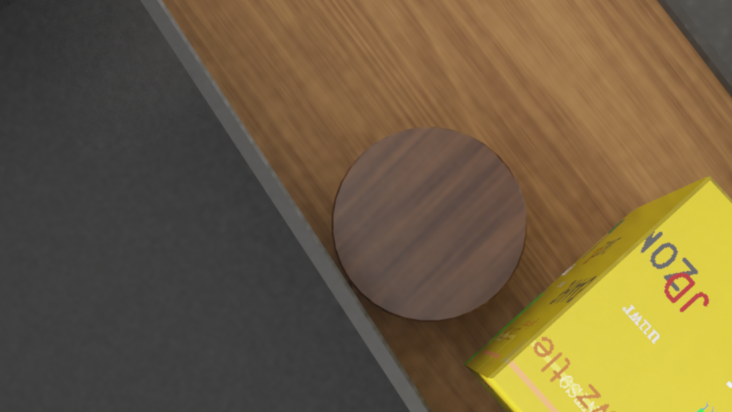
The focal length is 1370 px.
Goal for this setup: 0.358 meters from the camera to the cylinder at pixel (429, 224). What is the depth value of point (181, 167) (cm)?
38.1 cm.
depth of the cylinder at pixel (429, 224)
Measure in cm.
35 cm.
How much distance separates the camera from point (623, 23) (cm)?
38.5 cm.
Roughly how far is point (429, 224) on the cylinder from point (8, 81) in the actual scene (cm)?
12.7 cm.
